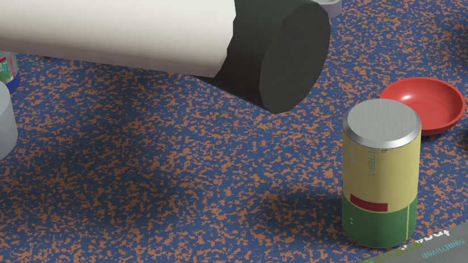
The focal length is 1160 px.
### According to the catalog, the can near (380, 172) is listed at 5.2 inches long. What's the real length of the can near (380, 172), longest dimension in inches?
5.2

